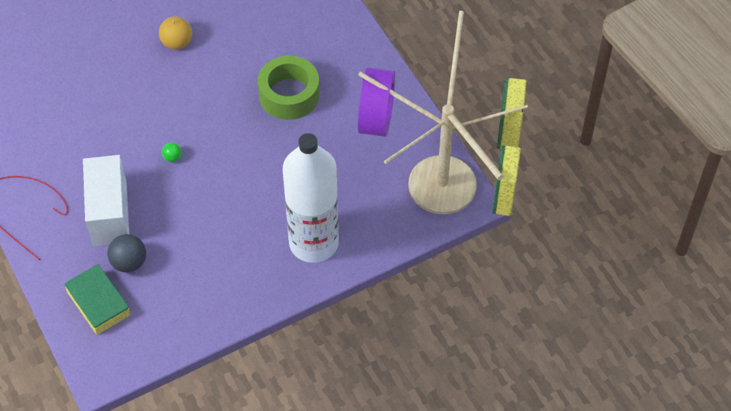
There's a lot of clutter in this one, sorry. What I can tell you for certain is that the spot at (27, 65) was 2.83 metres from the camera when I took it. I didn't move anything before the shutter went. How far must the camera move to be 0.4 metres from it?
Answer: 2.43 metres
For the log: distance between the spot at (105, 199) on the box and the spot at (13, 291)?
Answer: 1.03 metres
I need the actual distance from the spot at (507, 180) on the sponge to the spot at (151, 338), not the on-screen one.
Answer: 0.66 metres
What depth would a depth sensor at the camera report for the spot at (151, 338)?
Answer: 2.52 metres
